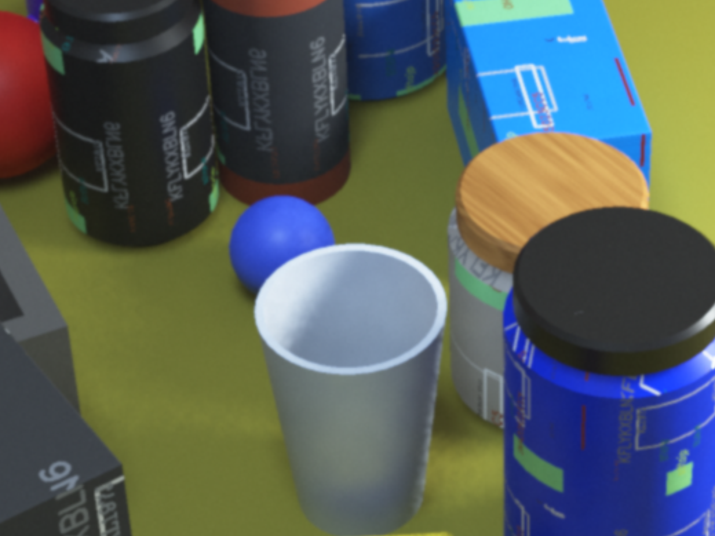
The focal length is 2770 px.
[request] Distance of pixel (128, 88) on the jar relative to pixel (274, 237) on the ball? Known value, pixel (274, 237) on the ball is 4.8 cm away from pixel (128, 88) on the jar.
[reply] 4.8 cm
